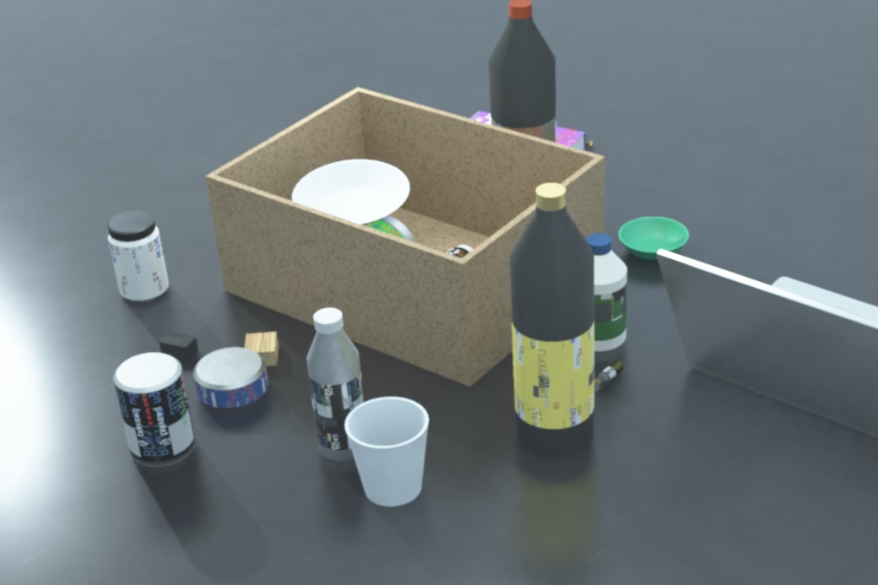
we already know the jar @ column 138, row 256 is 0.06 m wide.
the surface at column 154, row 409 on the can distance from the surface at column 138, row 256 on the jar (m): 0.34
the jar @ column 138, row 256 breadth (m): 0.06
